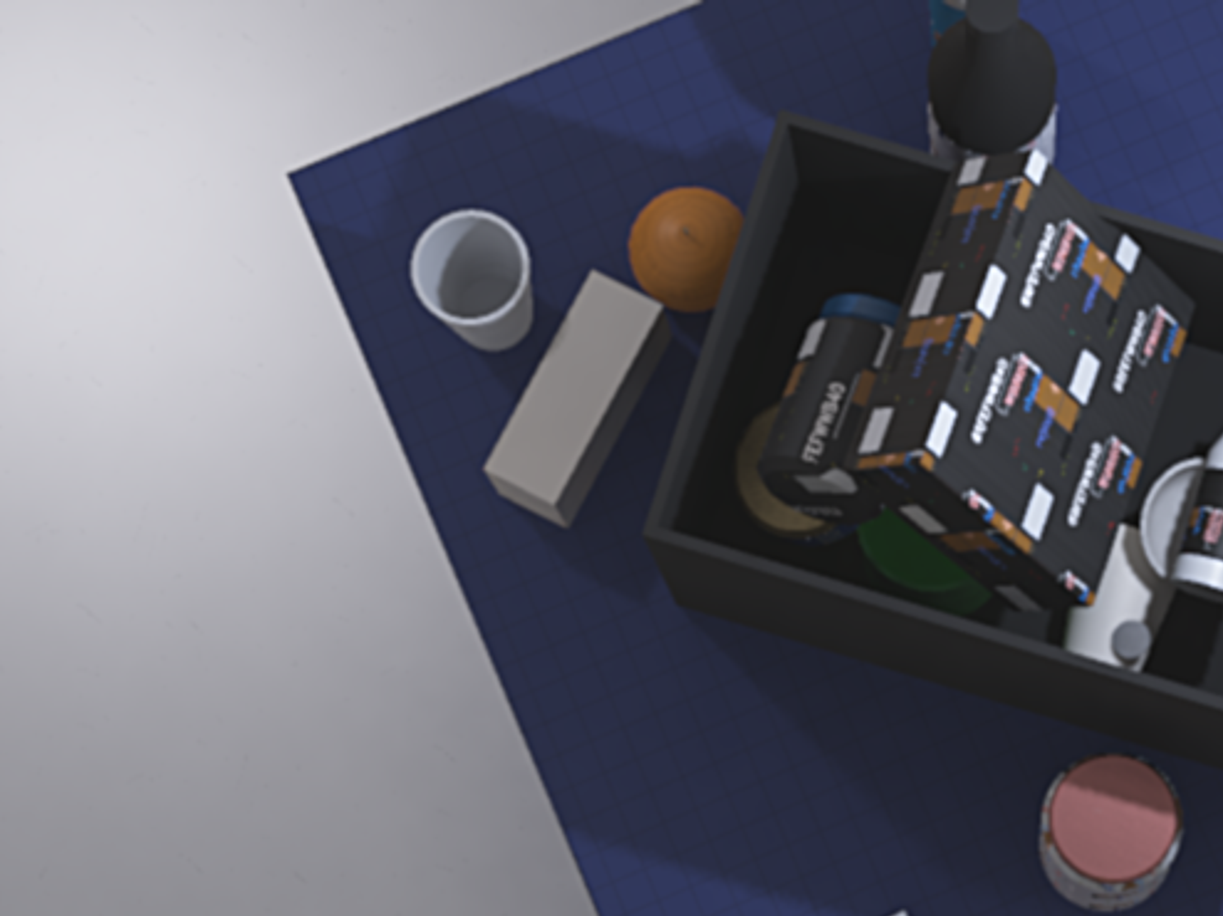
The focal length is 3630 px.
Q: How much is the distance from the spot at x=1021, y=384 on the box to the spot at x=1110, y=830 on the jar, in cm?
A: 27cm
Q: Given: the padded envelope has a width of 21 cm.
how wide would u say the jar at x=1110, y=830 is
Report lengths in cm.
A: 8cm
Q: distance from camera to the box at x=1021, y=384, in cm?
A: 203cm
